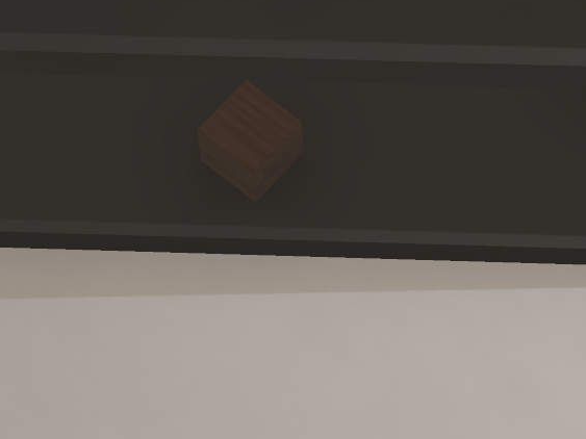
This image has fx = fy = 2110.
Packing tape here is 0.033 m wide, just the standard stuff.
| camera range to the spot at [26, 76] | 0.859 m |
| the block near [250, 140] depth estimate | 0.813 m |
